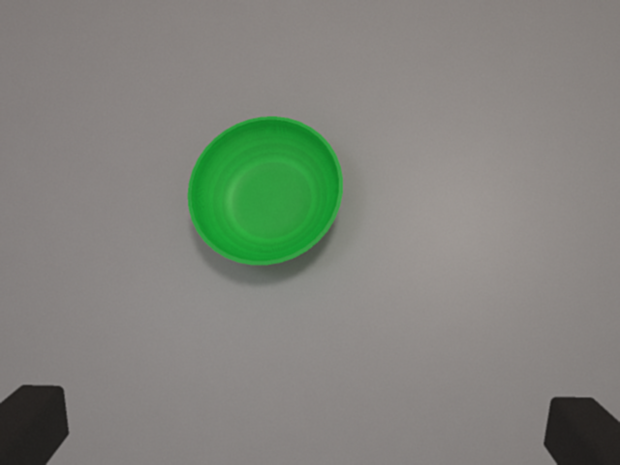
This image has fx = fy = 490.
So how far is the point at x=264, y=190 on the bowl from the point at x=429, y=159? about 137 mm
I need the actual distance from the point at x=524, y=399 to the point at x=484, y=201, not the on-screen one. about 147 mm
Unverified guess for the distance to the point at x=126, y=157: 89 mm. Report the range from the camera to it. about 433 mm
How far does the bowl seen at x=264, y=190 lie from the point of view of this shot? about 402 mm
